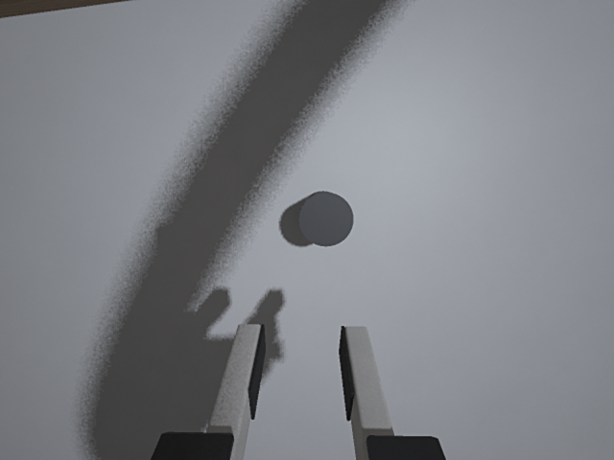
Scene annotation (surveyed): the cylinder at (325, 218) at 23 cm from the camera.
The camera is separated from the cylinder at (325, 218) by 23 cm.
